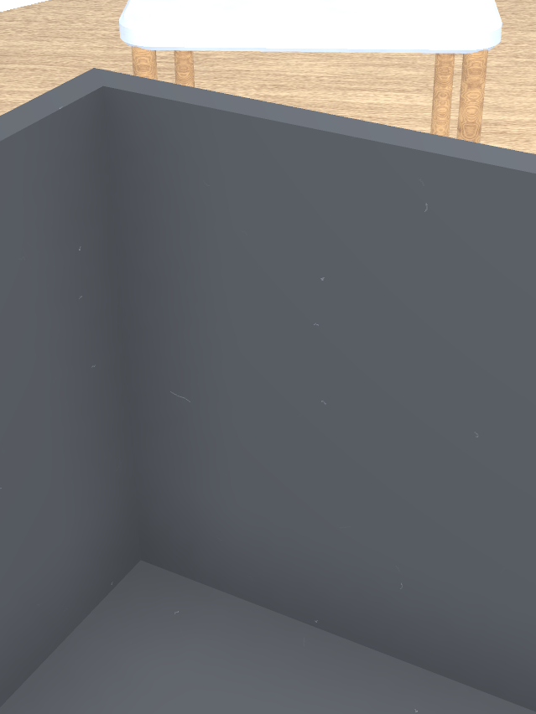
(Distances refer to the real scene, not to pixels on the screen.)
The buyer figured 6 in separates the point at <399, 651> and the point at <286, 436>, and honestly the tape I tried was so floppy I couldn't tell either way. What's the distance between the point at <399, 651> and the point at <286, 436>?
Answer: ~3 in
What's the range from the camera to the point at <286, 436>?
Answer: ~15 in
